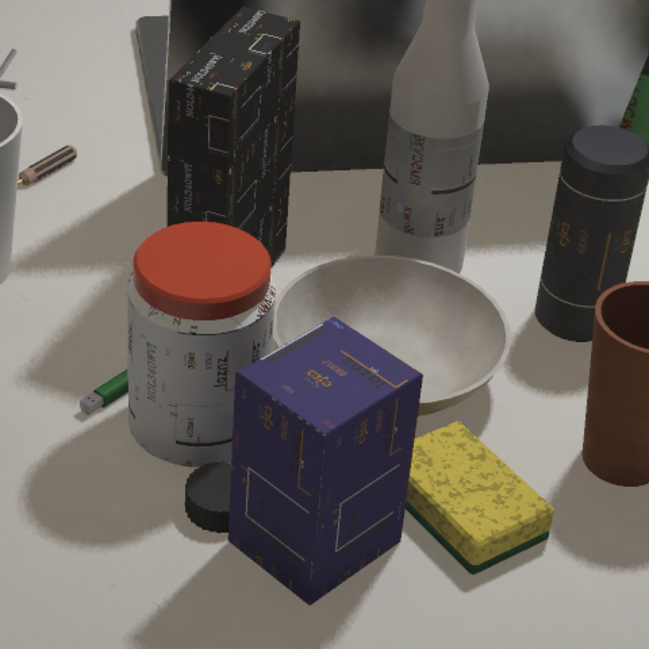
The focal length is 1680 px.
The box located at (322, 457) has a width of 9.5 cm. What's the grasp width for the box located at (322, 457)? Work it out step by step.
Actual size = 9.5 cm (your figure)
Answer: 9.5 cm
